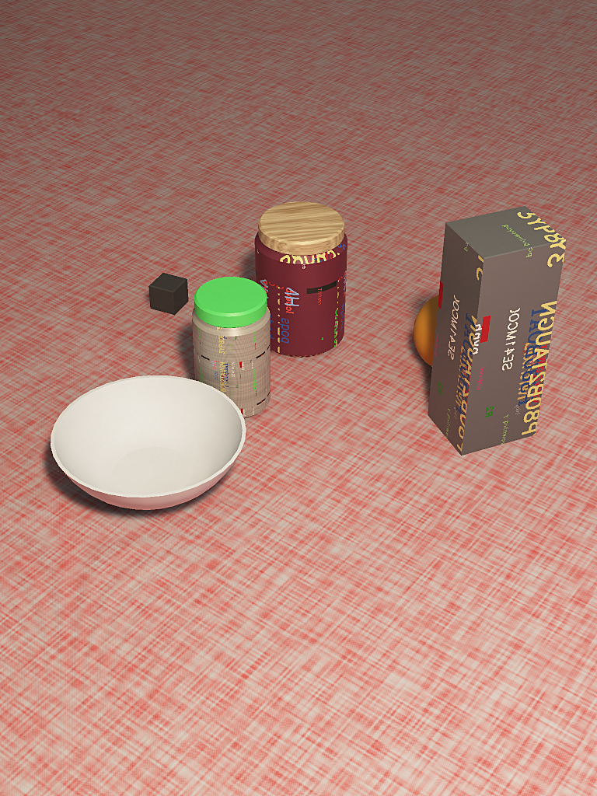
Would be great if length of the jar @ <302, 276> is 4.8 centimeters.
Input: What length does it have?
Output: About 14.6 centimeters
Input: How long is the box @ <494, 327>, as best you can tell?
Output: About 20.8 centimeters
